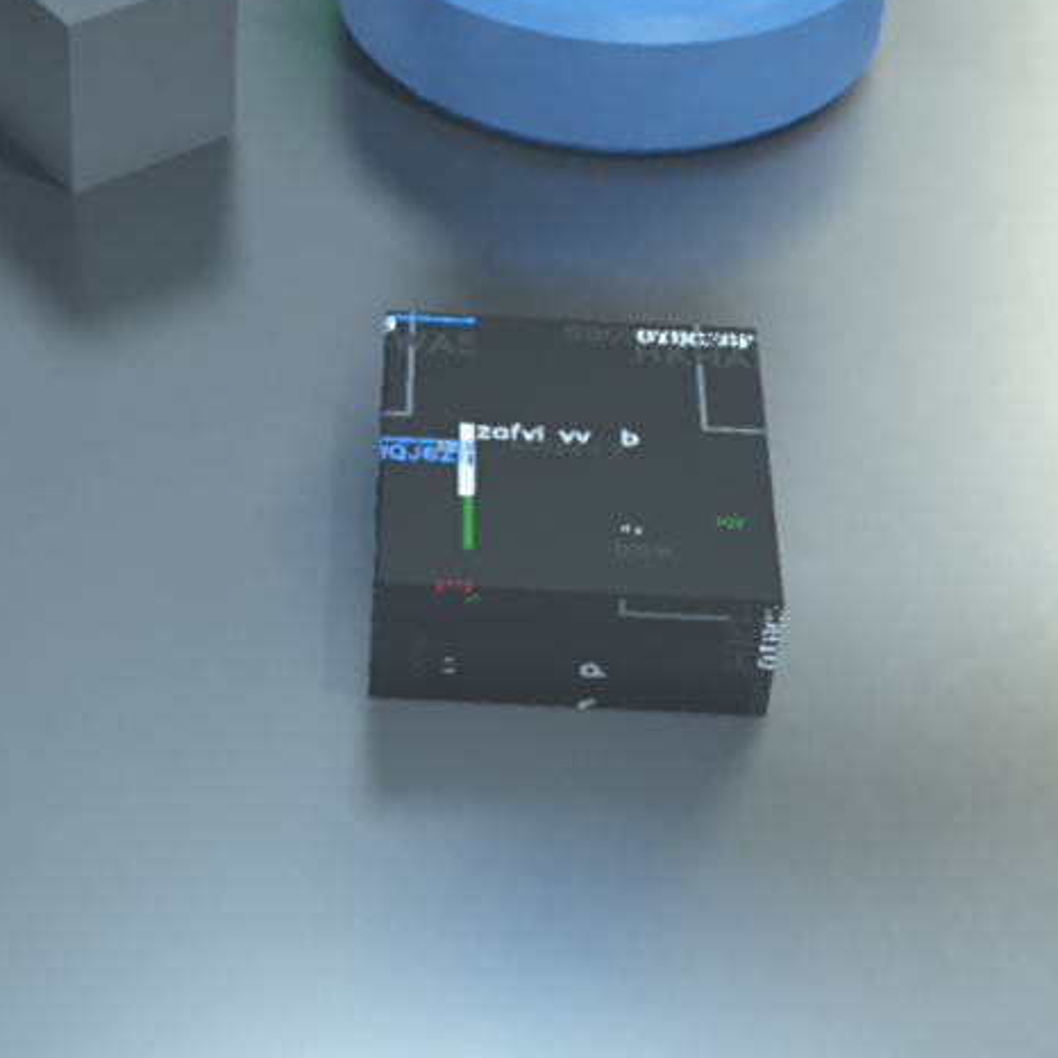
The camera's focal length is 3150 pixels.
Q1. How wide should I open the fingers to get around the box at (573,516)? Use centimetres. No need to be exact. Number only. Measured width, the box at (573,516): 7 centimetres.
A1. 7

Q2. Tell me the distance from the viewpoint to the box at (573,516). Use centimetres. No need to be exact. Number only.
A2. 55

